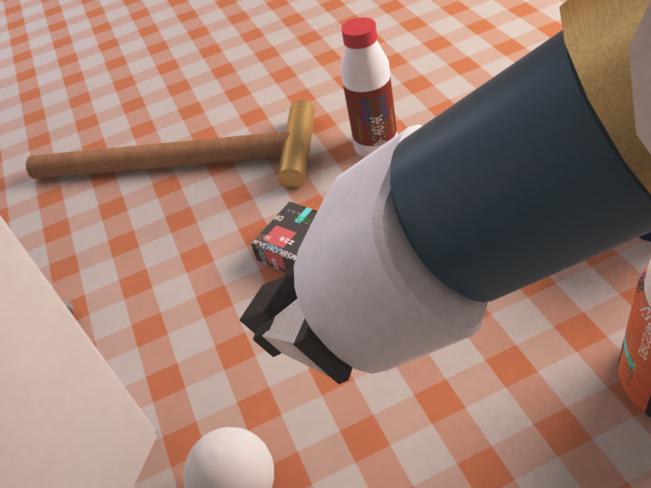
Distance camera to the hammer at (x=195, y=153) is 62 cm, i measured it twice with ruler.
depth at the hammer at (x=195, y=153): 62 cm
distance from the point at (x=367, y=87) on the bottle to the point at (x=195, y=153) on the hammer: 17.6 cm
